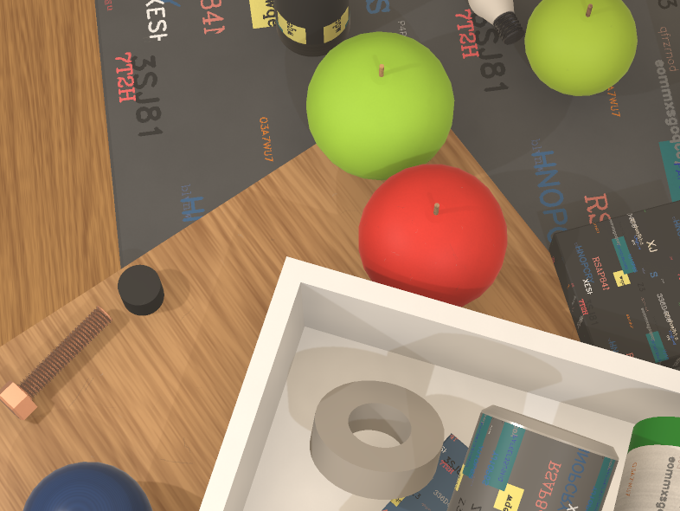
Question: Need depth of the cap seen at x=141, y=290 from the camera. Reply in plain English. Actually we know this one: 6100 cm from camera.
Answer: That 6100 cm doesn't fit this picture. I'd estimate 85.6 cm.

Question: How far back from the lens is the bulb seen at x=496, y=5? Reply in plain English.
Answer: 91 cm from the camera.

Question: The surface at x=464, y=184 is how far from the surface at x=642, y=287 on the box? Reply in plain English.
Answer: I'd say 11.3 cm.

